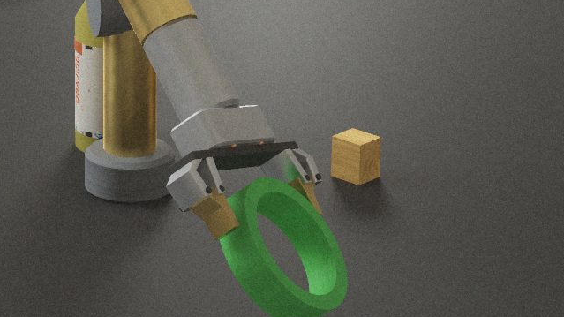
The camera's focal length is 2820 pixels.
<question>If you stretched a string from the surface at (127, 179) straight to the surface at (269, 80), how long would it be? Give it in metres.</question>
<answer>~0.32 m</answer>
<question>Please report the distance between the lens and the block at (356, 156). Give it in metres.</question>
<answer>~2.25 m</answer>
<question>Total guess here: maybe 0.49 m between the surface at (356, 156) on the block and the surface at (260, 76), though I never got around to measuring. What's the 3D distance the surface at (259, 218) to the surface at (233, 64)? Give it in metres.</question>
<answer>~0.36 m</answer>
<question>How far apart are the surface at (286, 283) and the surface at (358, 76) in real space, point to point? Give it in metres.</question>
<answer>~0.74 m</answer>
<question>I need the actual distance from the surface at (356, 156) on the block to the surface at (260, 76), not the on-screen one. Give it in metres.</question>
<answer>~0.27 m</answer>
